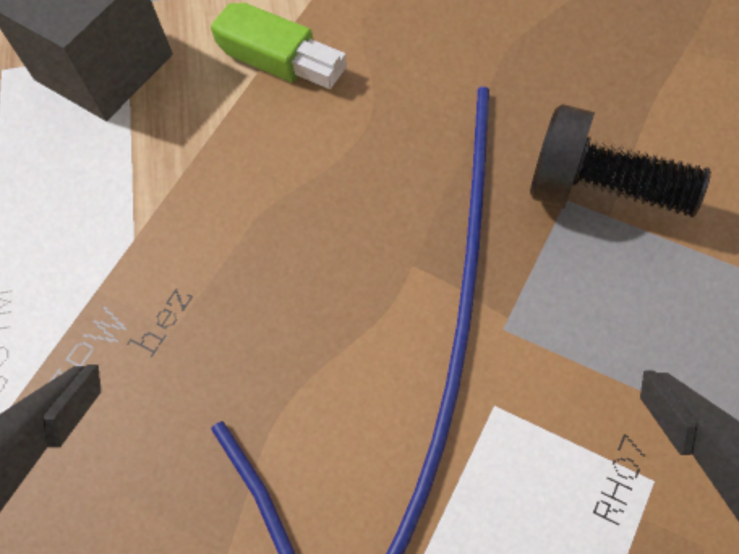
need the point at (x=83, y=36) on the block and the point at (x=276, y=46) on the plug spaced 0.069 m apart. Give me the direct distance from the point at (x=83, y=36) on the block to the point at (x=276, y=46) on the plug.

0.063 m.

